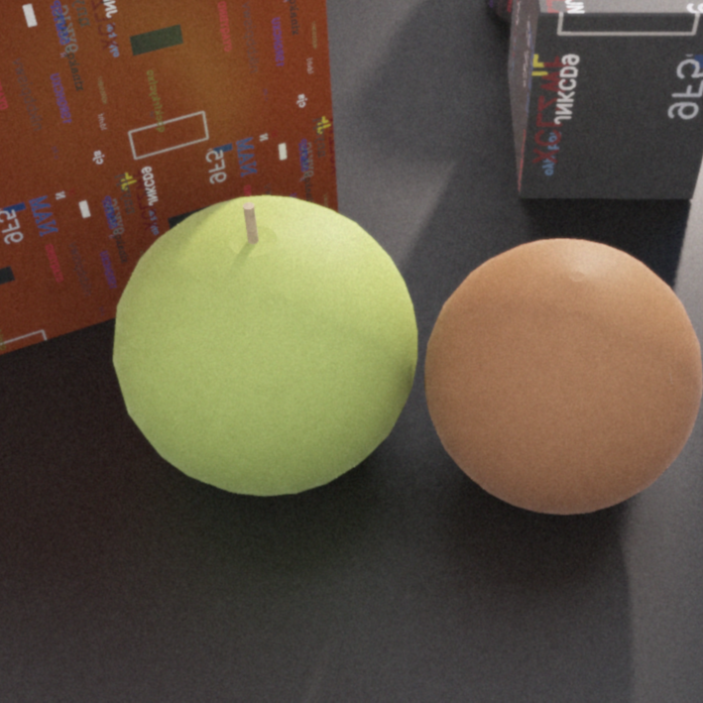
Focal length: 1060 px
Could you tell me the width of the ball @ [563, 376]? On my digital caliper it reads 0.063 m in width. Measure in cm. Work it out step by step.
Real span ≈ 6.3 cm (your figure)
No estimate is needed, so the answer is 6.3 cm.
